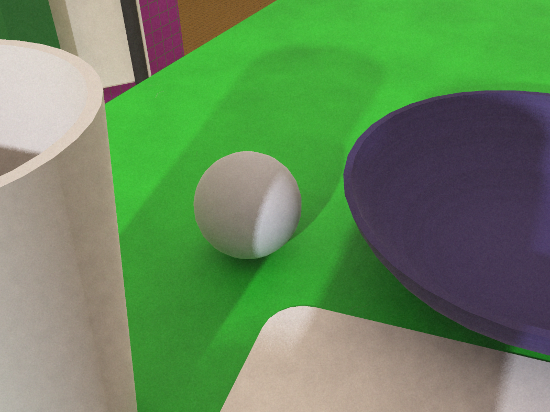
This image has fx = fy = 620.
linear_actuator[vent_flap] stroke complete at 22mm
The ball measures 41mm across.
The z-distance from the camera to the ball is 225mm.
